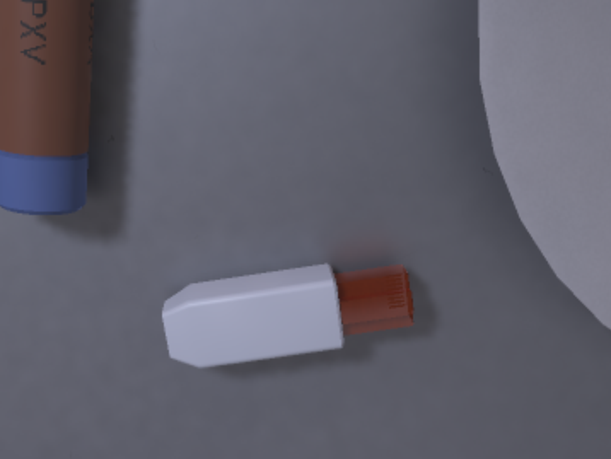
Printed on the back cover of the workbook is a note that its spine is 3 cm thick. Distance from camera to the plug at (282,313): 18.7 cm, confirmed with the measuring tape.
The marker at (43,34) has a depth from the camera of 16.5 cm.
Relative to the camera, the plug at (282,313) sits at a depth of 18.7 cm.
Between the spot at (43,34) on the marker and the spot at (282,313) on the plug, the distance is 7.1 cm.
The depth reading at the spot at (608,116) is 18.6 cm.
